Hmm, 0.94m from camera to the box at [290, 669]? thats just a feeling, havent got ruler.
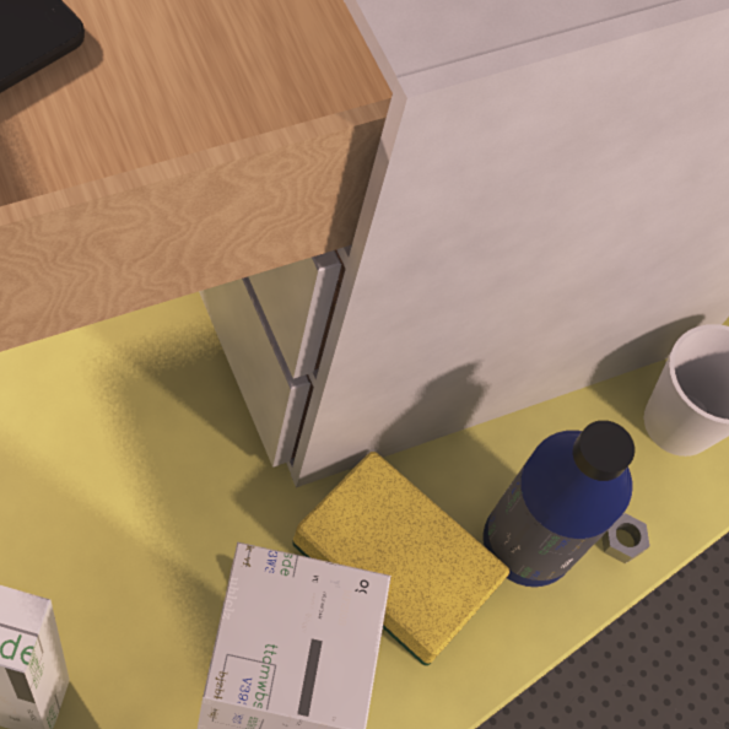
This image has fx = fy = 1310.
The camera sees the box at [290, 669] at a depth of 0.587m.
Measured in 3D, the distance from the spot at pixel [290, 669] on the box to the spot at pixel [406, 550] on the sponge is 0.225m.
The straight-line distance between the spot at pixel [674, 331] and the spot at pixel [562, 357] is 0.094m.
